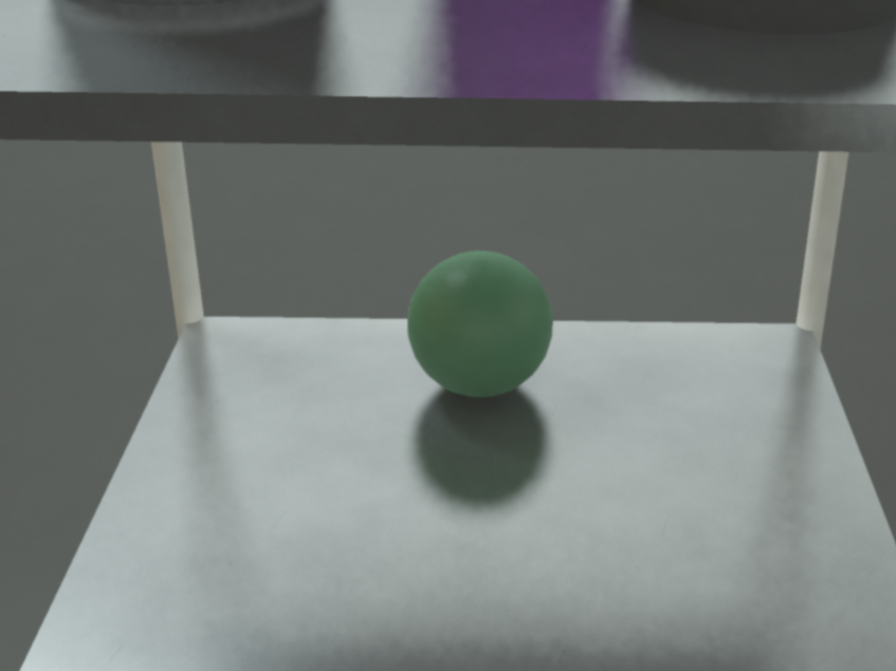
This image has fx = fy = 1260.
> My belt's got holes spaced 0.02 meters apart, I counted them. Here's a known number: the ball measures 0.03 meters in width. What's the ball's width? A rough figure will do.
0.03 meters
